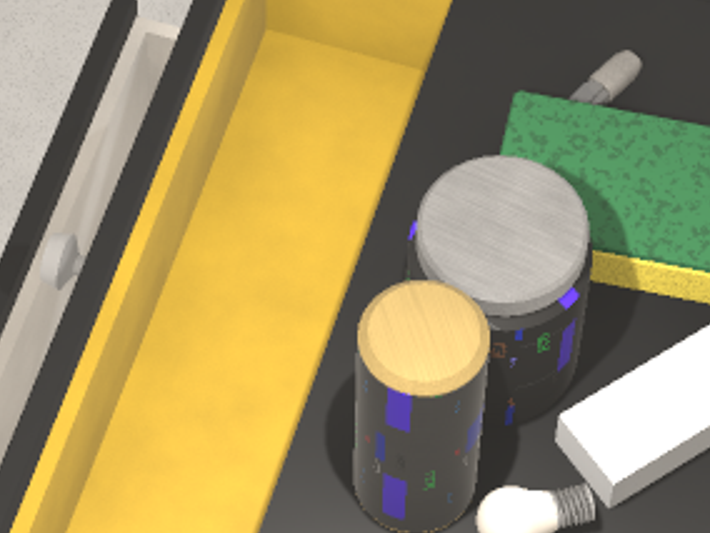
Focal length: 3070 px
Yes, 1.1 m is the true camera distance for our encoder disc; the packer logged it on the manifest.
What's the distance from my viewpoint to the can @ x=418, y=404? 1.22 m
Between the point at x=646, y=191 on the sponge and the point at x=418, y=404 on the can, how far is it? 0.21 m
